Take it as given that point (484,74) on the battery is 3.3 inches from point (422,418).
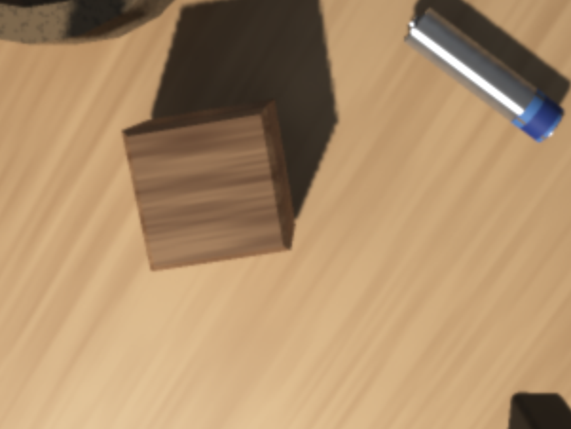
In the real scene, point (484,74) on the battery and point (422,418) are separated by 3.3 inches, point to point.
